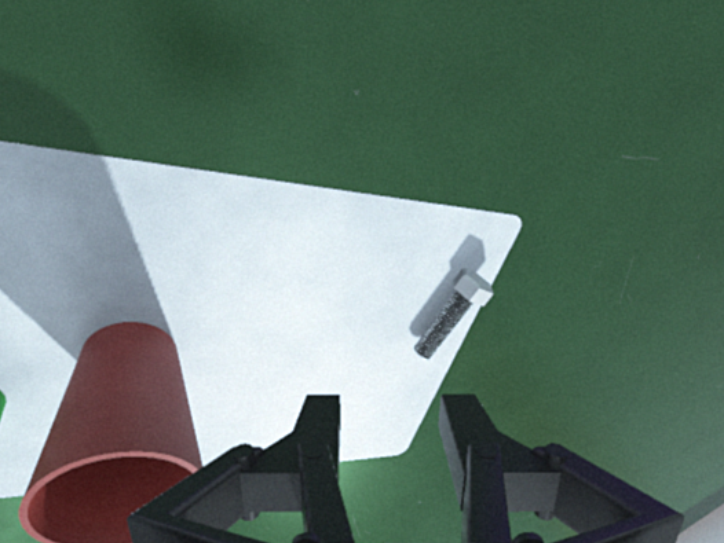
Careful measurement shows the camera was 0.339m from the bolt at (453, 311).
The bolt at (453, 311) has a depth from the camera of 0.339m.
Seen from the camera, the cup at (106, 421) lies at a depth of 0.208m.
